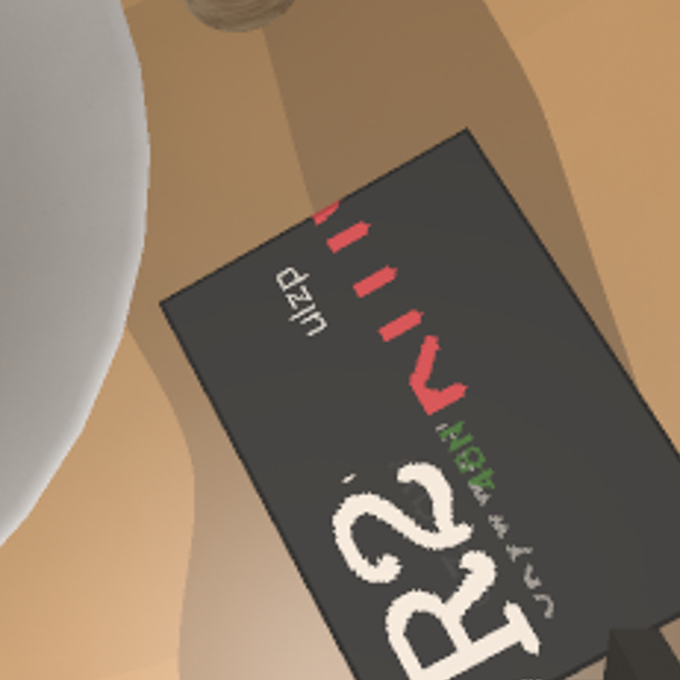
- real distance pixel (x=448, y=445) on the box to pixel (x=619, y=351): 48 mm
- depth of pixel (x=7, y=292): 178 mm
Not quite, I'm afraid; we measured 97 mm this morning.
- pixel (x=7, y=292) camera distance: 97 mm
